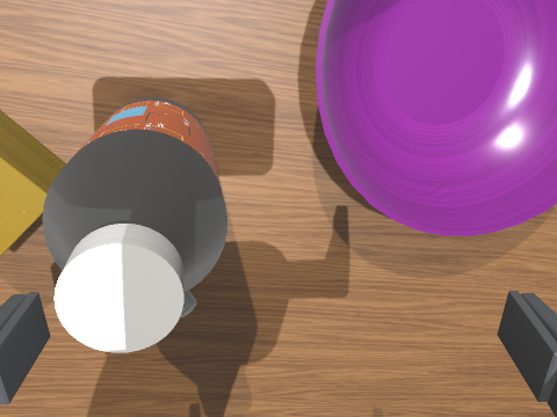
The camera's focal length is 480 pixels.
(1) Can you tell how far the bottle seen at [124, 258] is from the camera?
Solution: About 0.112m.
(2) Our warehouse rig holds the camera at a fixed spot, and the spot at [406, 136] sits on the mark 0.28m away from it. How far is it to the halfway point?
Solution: 0.14m.
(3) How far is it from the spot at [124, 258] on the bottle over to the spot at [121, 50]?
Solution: About 0.166m.
